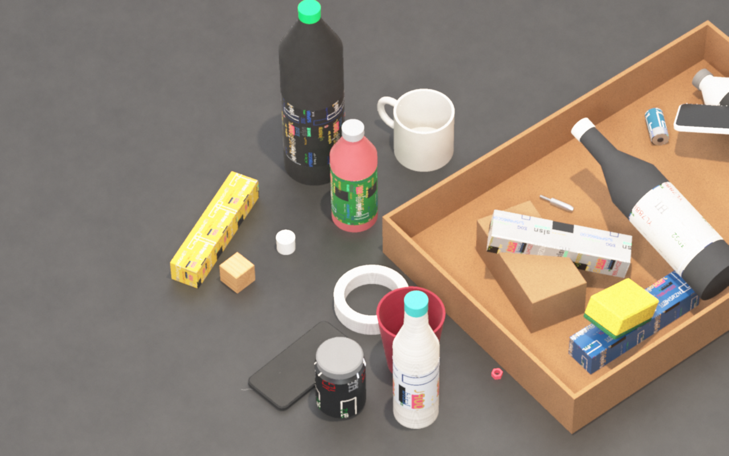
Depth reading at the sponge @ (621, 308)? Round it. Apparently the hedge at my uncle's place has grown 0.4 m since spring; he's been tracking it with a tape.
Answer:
3.9 m
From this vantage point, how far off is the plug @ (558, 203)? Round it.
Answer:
4.1 m
